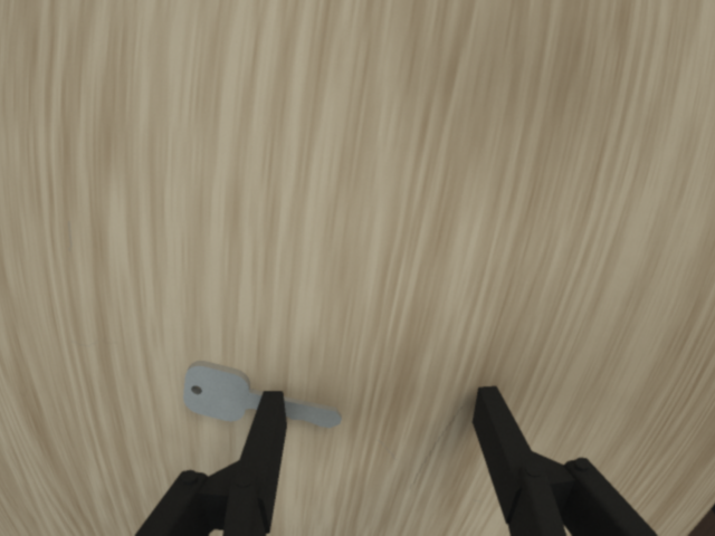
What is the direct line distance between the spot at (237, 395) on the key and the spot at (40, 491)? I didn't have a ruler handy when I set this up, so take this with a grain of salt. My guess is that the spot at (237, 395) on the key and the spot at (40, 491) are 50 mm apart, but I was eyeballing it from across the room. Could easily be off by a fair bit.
~148 mm

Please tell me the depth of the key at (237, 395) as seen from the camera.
~149 mm

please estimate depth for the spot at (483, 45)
~109 mm

